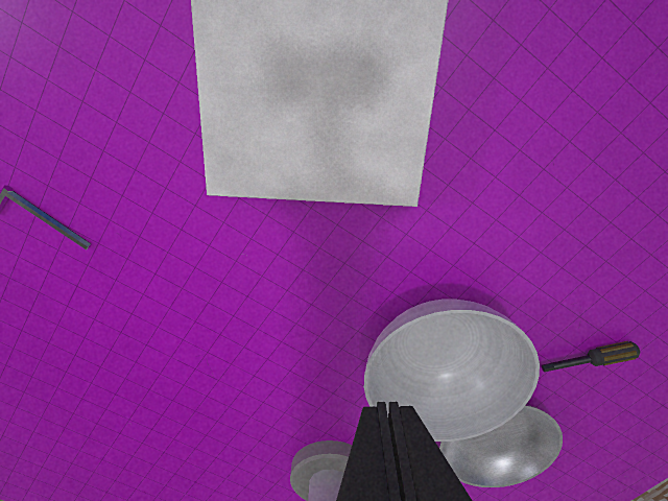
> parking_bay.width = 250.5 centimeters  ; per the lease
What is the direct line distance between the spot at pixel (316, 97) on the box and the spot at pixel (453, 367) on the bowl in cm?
29.1 centimeters
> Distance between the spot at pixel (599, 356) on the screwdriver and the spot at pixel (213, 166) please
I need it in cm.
38.7 centimeters
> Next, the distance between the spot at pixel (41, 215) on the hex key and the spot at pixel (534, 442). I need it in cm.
52.8 centimeters
